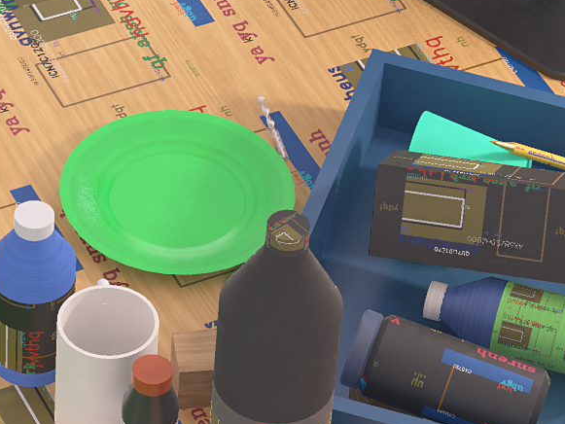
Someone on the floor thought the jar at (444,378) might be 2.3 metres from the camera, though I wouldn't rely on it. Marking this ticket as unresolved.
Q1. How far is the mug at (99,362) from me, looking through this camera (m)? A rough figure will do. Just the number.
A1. 2.5

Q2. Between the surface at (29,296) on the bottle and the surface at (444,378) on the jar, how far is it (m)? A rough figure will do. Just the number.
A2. 0.3

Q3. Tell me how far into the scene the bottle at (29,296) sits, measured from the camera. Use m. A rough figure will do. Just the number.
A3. 2.6

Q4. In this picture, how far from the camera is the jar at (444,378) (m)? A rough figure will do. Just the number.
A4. 2.6

